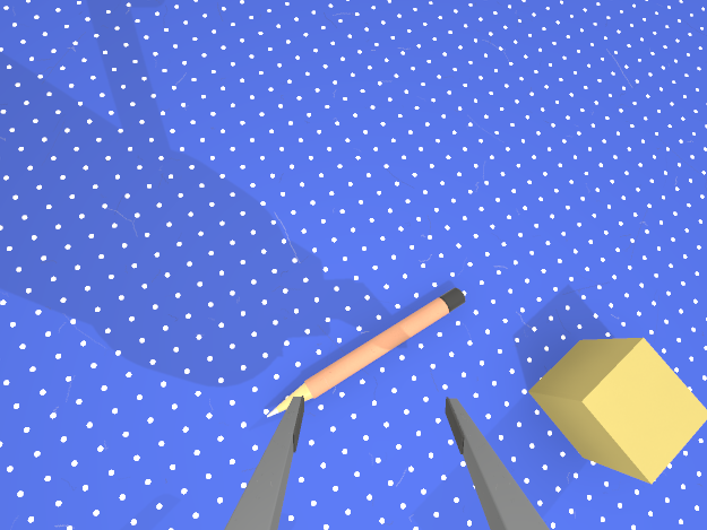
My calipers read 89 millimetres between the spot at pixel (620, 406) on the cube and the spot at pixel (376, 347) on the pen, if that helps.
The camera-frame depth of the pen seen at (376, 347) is 164 millimetres.
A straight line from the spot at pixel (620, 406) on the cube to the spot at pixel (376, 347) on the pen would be 89 millimetres long.
